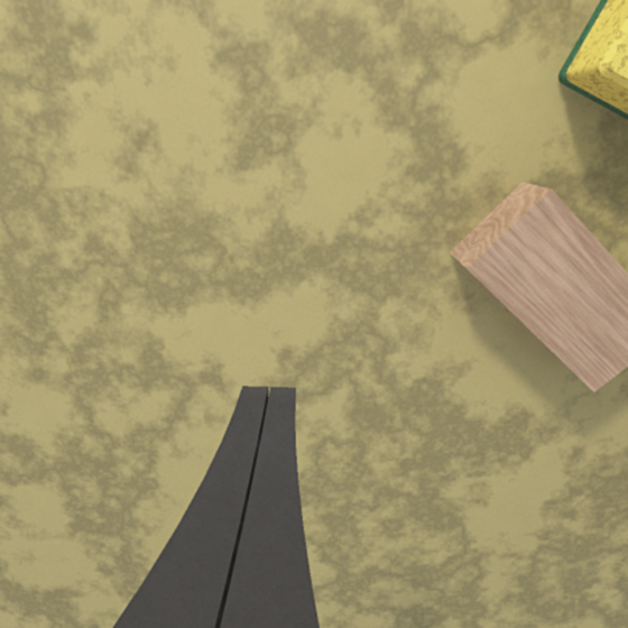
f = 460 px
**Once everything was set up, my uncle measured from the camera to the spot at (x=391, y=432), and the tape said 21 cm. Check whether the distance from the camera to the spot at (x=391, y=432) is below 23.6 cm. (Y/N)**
Y

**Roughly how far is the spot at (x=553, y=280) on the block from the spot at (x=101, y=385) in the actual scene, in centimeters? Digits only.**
18.7

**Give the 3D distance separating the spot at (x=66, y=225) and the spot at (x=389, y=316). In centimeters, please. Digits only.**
13.2

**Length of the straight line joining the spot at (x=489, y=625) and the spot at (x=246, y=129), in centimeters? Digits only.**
28.5

